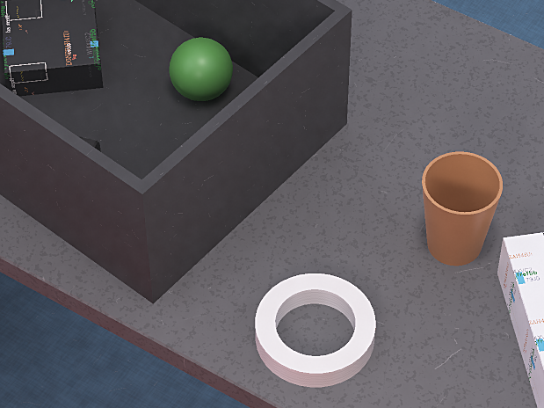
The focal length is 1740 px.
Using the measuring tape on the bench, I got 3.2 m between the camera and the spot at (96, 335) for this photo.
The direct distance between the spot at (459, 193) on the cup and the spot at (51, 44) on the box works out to 0.57 m.
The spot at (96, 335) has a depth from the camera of 3.2 m.
